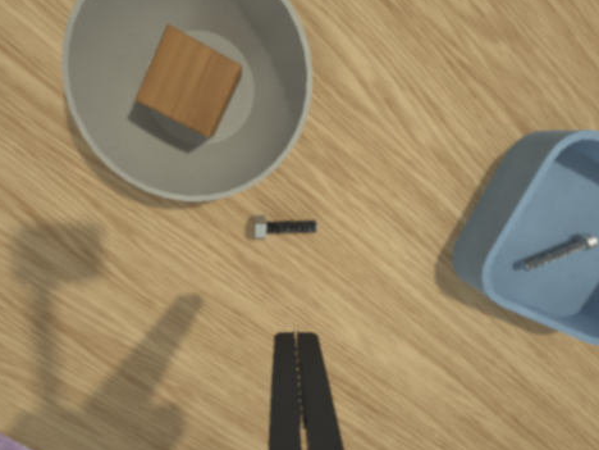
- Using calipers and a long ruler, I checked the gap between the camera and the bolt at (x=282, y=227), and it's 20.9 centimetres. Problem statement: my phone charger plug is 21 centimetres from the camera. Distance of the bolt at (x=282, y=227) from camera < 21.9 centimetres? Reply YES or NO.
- YES
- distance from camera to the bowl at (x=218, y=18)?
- That's 17.3 centimetres.
